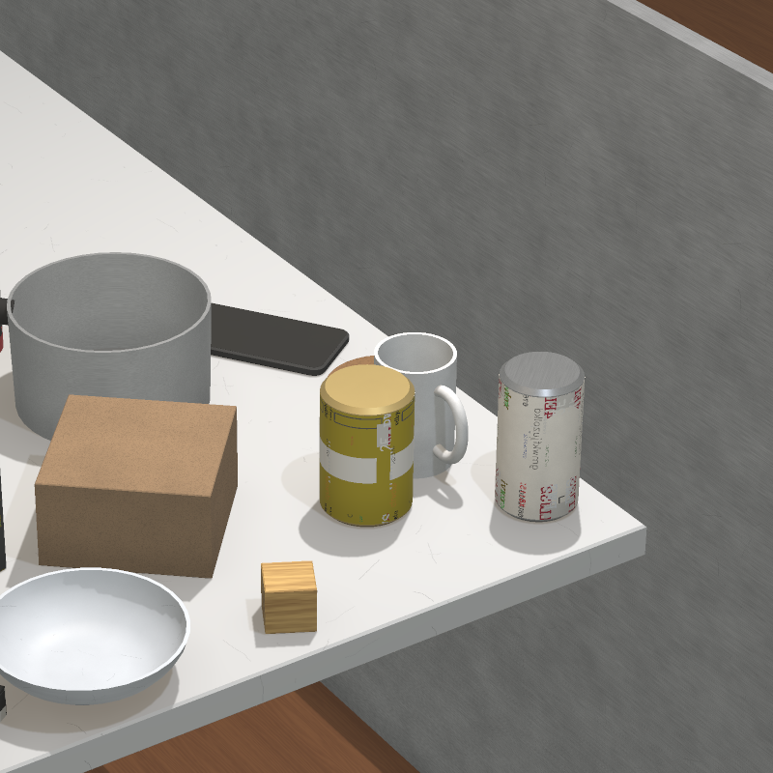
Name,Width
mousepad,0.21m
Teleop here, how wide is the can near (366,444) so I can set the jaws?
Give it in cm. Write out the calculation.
Depth ≈ 237.4 cm
Endpoints: (320, 445), (413, 445)
Apparent size = 413 − 320 = 93 px
Focal length ≈ 3040 px
Physical size = depth × apparent size ÷ focal length = 237.4 × 93 ÷ 3040 = 7.3 cm
